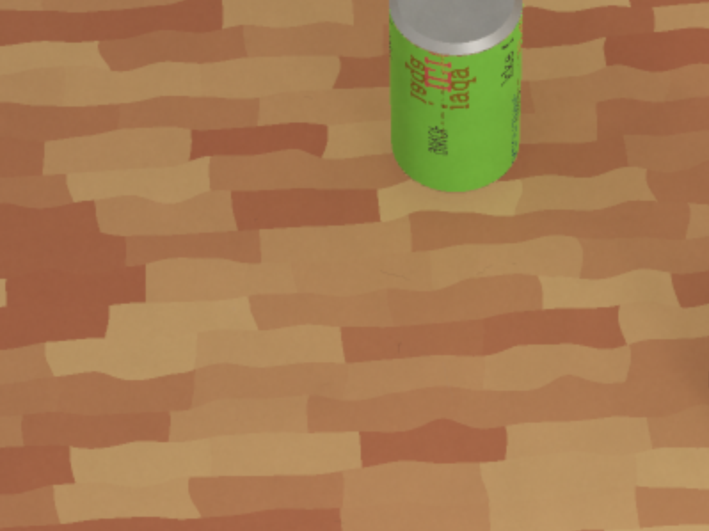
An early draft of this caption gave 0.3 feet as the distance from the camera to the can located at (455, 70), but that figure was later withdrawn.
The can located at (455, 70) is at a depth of 7 feet.
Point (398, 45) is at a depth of 7.1 feet.
